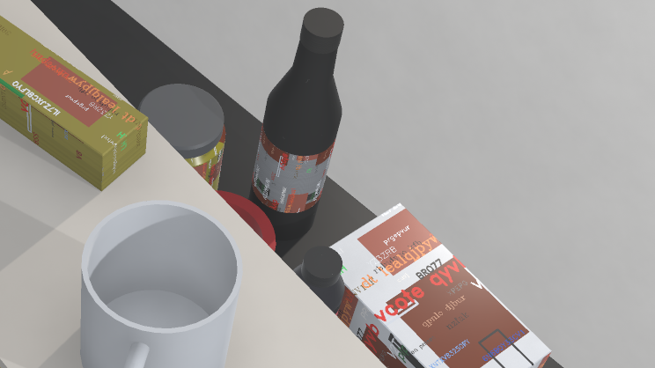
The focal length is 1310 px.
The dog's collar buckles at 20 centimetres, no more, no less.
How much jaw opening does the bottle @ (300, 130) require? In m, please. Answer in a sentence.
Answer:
The true width of the bottle @ (300, 130) is 0.058 metres.
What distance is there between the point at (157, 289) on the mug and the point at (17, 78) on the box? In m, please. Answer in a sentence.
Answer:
A straight line from the point at (157, 289) on the mug to the point at (17, 78) on the box would be 0.168 metres long.
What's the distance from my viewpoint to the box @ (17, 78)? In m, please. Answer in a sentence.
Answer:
The depth of the box @ (17, 78) is 0.84 metres.
